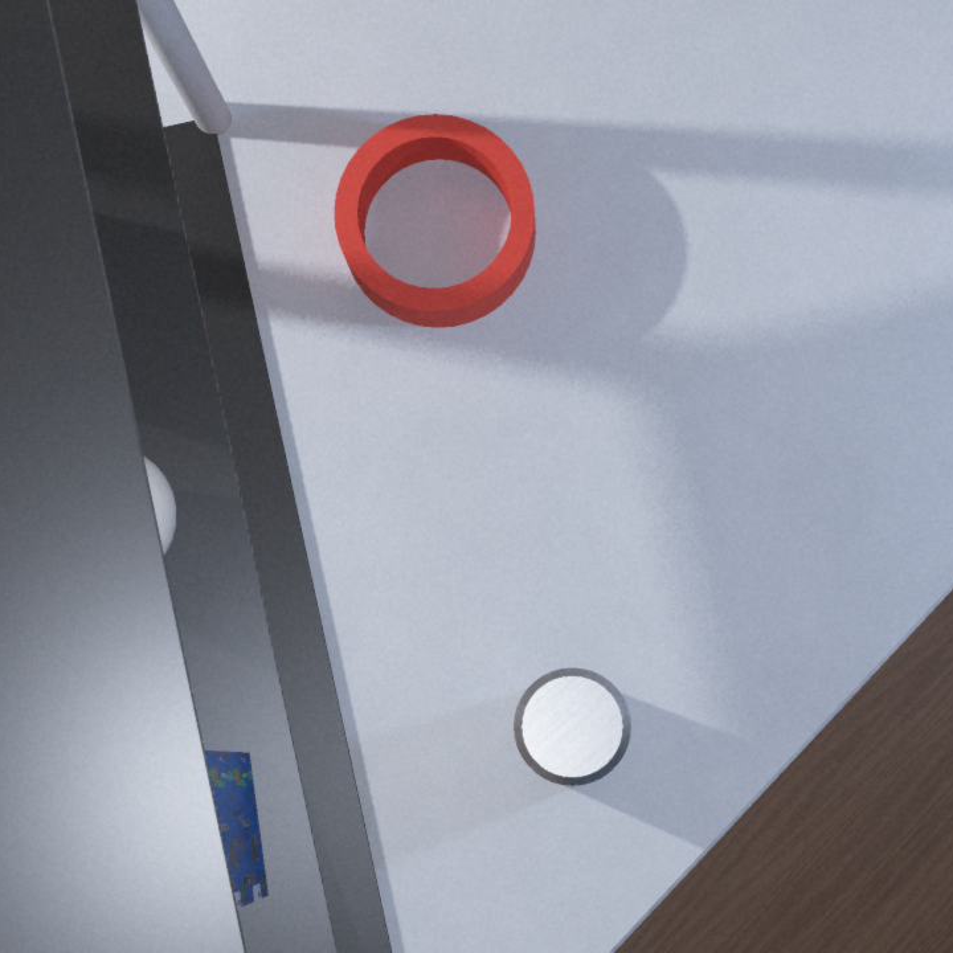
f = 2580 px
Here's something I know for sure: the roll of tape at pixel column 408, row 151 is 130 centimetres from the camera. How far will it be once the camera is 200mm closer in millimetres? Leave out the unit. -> 1100
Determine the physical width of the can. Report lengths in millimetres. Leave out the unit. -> 52
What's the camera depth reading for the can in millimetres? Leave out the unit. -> 1162
